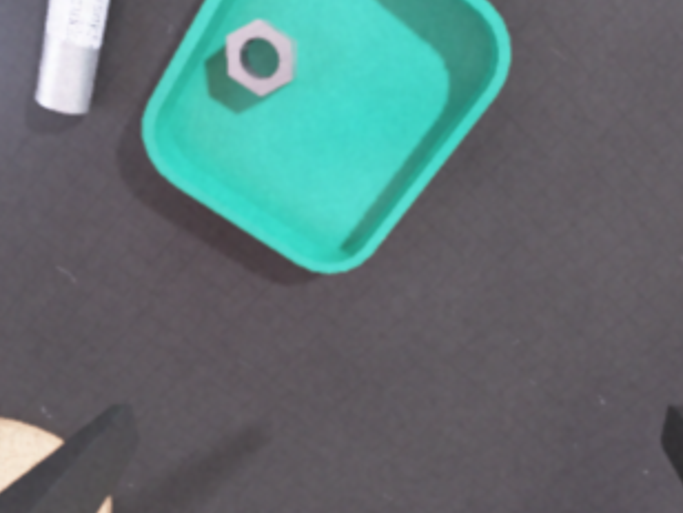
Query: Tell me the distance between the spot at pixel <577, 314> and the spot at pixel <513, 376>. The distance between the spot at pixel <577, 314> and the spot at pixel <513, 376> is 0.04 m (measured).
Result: 0.04 m
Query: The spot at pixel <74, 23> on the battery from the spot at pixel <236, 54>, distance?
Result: 0.049 m
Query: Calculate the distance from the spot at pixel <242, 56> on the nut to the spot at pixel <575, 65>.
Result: 0.113 m
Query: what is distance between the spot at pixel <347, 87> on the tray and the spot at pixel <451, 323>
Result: 0.103 m
